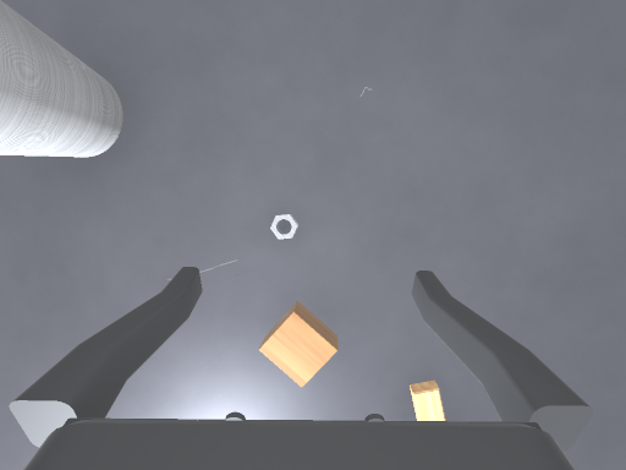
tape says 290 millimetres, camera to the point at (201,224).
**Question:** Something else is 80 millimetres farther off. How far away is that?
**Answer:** 370 millimetres

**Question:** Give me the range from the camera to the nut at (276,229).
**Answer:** Approx. 275 millimetres

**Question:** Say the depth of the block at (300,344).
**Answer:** Approx. 265 millimetres

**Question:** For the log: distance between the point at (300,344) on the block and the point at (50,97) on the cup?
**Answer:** Approx. 249 millimetres

